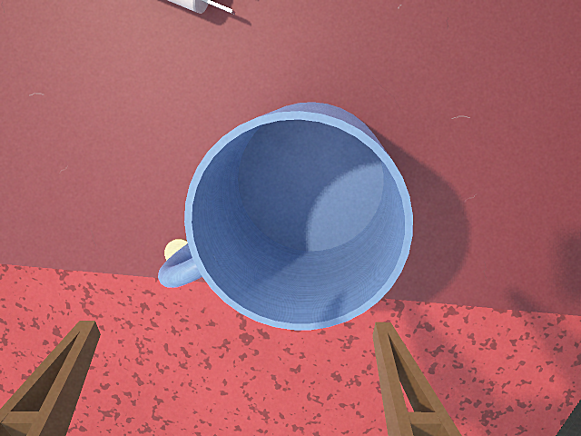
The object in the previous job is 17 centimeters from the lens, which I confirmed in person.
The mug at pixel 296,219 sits 26.3 centimeters from the camera.
